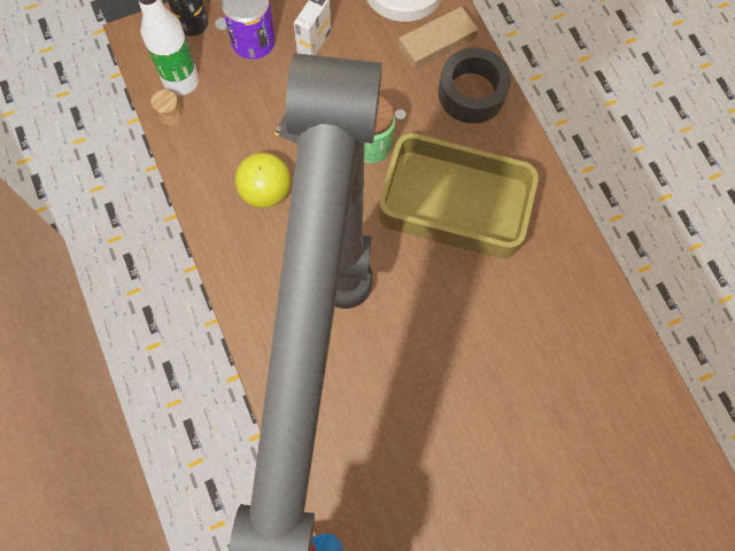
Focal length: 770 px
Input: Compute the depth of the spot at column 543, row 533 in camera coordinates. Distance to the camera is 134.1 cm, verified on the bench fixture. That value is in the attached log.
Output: 134.1 cm
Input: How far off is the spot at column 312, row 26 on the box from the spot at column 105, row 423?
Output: 118.8 cm
